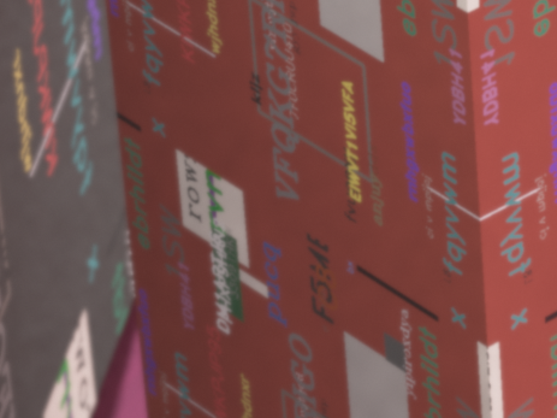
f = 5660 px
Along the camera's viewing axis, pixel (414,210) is 64 cm out.
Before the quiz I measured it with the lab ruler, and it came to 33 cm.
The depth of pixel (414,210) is 33 cm.
